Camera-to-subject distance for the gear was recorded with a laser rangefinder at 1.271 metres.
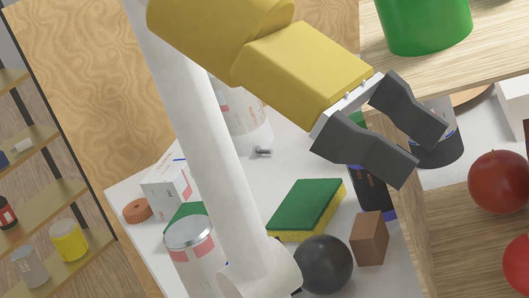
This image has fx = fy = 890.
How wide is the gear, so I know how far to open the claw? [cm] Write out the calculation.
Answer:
Distance ≈ 127.1 cm (from the question)
Edge pixels: (124, 217), (149, 205)
Size in pixels = √((149 − 124)² + (217 − 205)²) = 28 px
True size = distance × size in pixels ÷ focal length = 127.1 × 28 ÷ 890 = 4.0 cm
